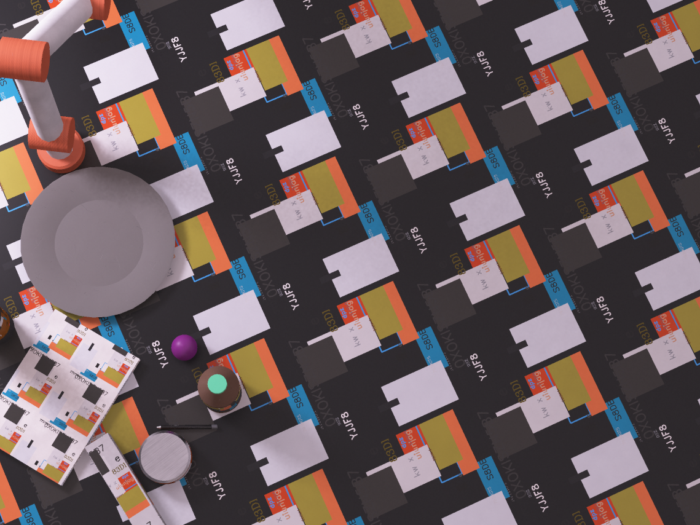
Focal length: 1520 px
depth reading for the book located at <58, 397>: 250 cm.
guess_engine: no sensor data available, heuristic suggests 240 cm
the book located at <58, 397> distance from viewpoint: 250 cm.
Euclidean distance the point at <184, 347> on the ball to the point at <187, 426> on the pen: 13 cm.
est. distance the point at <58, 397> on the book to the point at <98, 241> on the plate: 27 cm.
